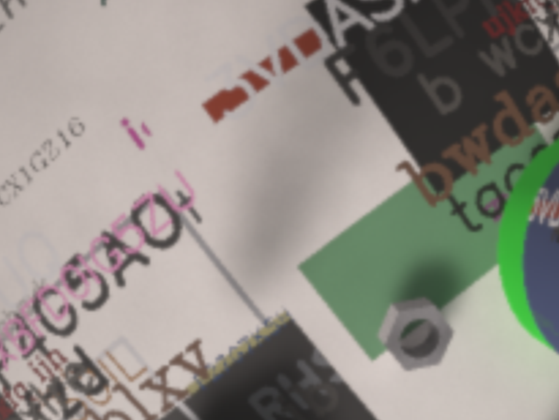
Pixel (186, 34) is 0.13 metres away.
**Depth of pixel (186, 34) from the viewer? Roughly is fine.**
0.13 metres

